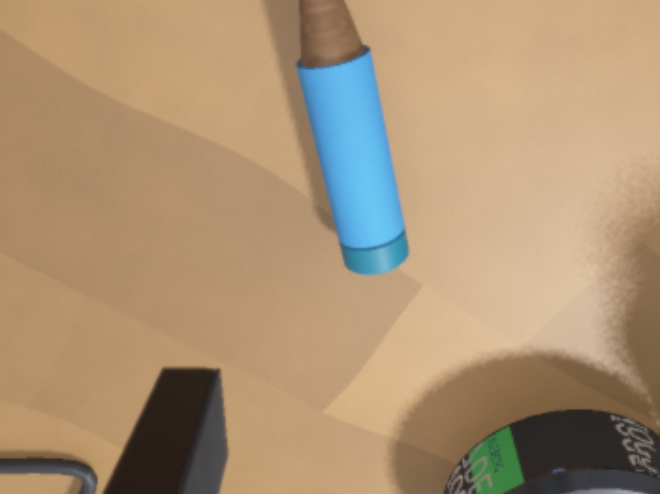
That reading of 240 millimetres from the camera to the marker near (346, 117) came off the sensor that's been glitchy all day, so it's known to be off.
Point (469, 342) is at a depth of 244 millimetres.
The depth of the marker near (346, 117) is 190 millimetres.
